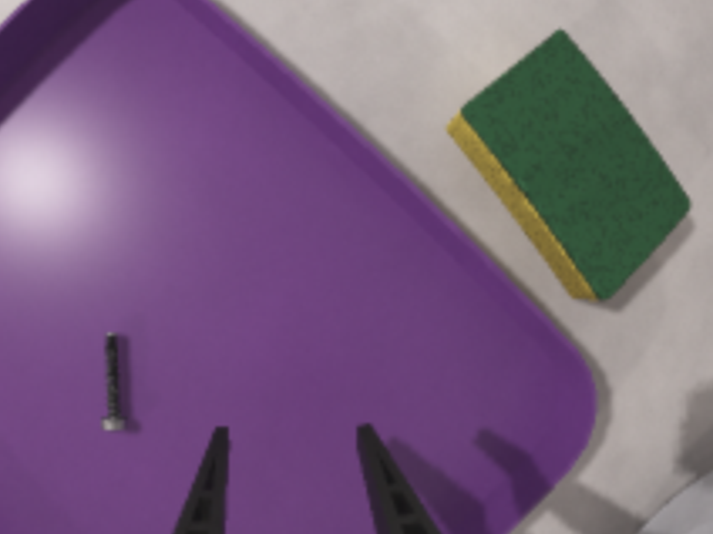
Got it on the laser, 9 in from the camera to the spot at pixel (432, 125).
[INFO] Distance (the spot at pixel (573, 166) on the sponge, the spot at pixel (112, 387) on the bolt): 8 in
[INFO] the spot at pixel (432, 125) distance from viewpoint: 9 in
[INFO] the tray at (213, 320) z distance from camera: 8 in
